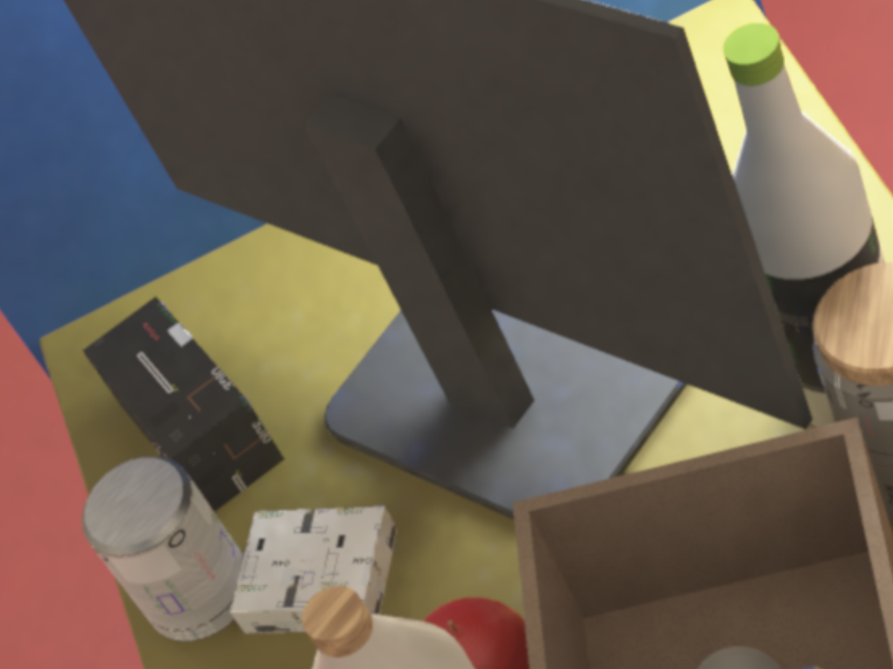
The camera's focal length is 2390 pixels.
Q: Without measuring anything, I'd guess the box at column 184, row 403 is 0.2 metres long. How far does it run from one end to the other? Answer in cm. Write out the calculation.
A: Distance ≈ 160.8 cm
Endpoints: (119, 324), (250, 484)
Apparent size = √((250 − 119)² + (484 − 324)²) = 207 px
Physical size = distance × apparent size / focal length = 160.8 × 207 / 2390 = 13.9 cm
